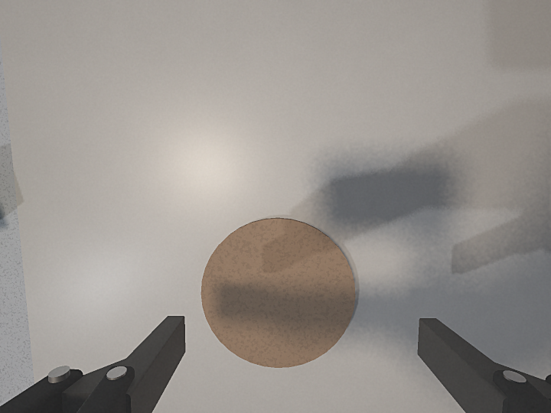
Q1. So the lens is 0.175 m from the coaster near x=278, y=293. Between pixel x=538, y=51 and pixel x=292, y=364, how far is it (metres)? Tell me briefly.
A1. I get 0.239 m.

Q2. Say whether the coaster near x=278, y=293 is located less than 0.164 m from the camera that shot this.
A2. no

